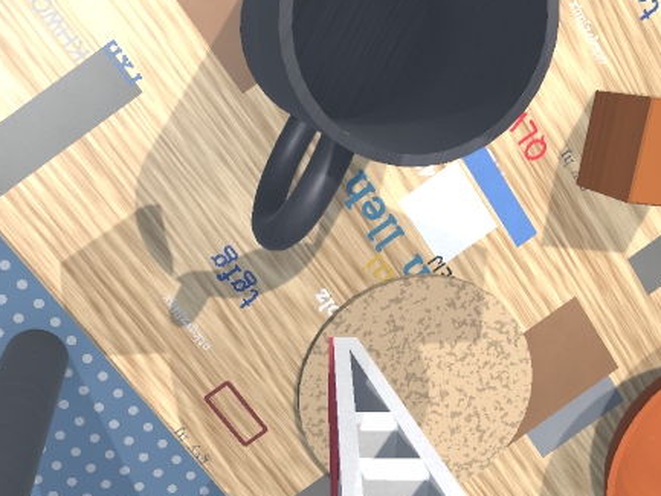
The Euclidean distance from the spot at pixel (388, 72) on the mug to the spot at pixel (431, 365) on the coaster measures 11.2 centimeters.
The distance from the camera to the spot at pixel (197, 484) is 119.2 centimeters.
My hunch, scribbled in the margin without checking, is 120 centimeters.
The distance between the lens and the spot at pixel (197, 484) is 119.2 centimeters.
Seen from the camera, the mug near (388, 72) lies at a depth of 26.8 centimeters.
